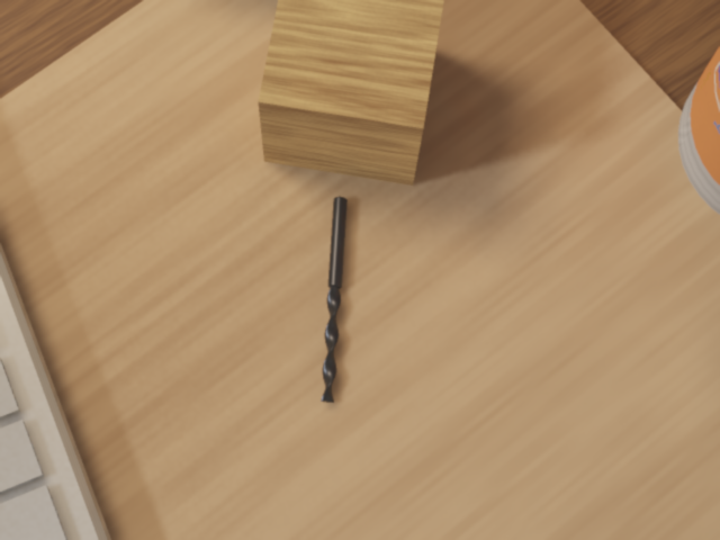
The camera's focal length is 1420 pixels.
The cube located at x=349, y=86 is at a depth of 38 centimeters.
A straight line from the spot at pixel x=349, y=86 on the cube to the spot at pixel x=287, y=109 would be 1.8 centimeters long.
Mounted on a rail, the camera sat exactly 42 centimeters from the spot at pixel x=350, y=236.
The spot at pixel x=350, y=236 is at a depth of 42 centimeters.
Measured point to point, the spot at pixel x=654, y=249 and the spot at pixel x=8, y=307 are 18.9 centimeters apart.
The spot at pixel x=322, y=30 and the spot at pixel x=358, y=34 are 1 centimeter apart.
